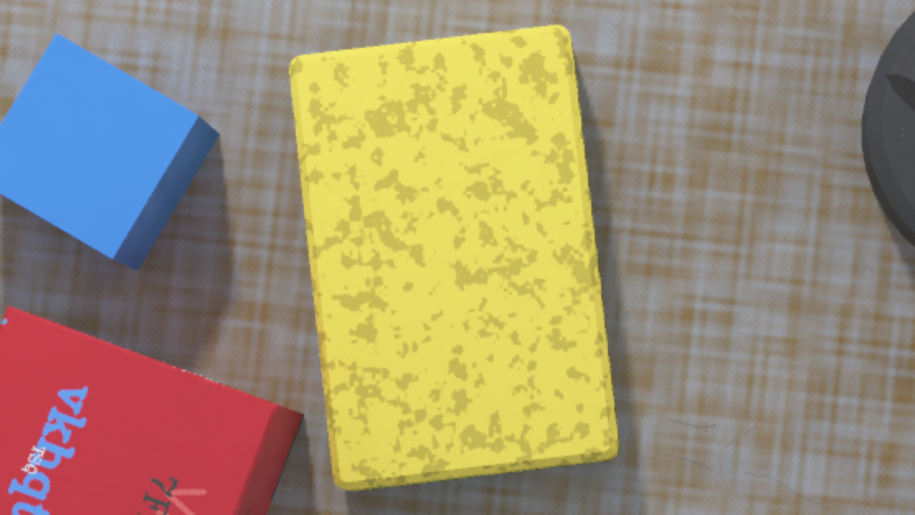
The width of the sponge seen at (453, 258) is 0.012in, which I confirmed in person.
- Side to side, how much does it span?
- I think there's been a mix-up: it looks like 2.9in, not 0.012in.
